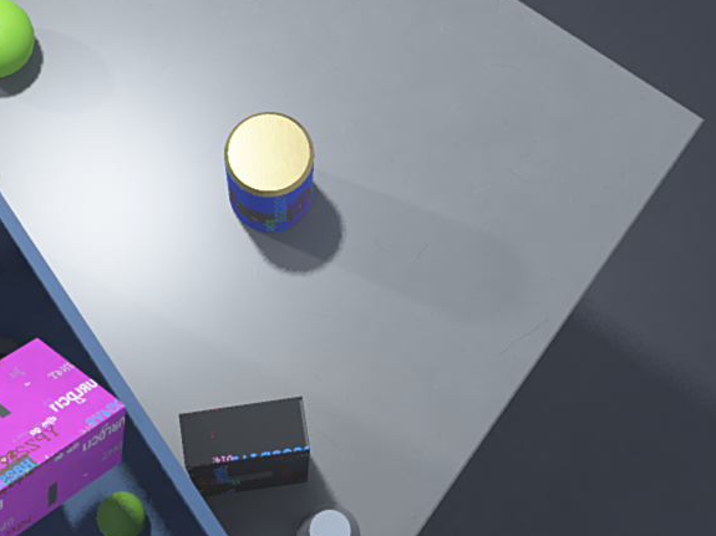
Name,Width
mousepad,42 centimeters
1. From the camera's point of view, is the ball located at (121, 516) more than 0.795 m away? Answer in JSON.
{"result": true}
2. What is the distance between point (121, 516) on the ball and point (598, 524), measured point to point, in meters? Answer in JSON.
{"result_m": 1.039}
